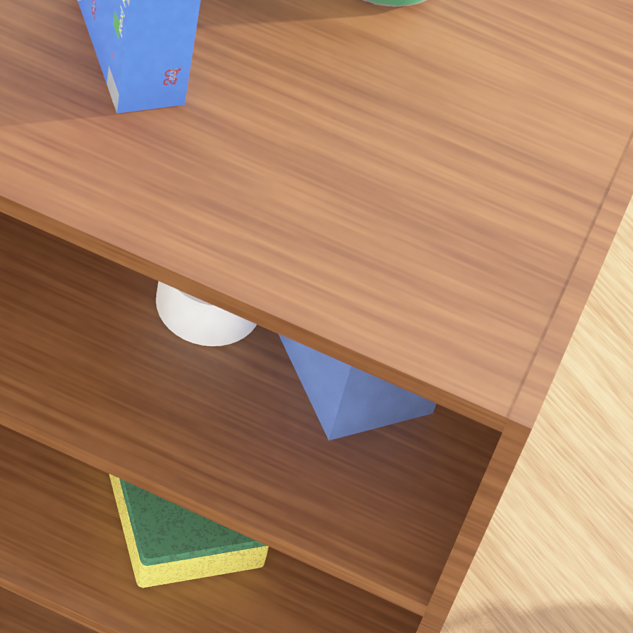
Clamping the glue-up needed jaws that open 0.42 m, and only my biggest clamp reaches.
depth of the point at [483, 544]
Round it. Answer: 1.12 m.
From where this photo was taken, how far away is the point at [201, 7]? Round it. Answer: 0.76 m.
